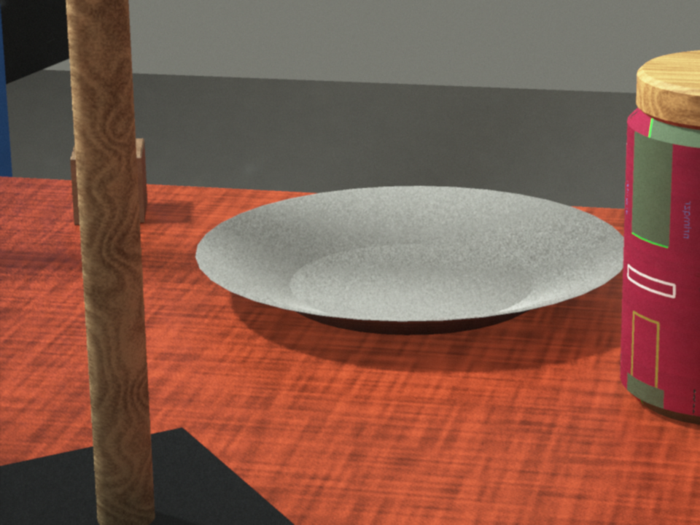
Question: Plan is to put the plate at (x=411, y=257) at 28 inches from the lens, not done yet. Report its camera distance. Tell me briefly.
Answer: Around 37 inches.

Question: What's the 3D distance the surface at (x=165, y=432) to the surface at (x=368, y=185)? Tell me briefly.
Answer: Roughly 144.4 inches.

